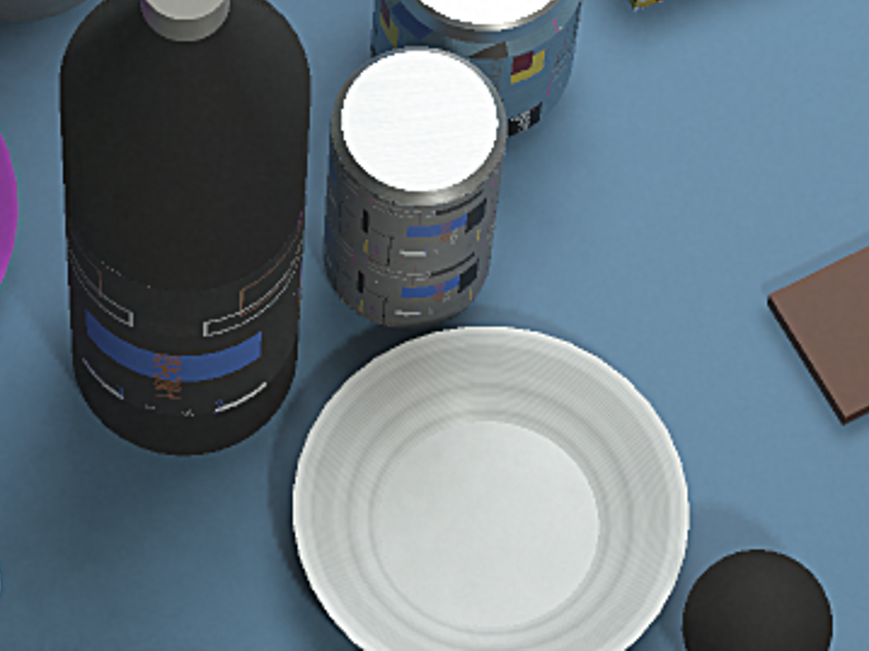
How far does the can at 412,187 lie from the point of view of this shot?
Approximately 1.84 m.

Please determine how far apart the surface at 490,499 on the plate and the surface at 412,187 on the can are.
Approximately 0.14 m.

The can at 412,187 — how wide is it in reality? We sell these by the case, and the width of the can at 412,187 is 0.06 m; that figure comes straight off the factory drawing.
0.06 m.

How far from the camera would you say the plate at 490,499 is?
Approximately 1.8 m.

